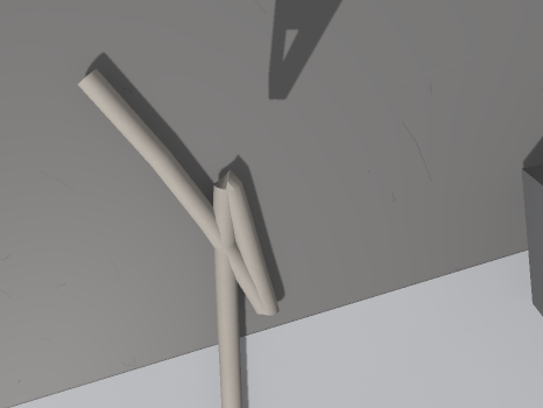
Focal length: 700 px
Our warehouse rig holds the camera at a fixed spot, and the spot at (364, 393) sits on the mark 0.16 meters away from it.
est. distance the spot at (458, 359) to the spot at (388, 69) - 0.067 meters
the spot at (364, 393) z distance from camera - 0.16 meters
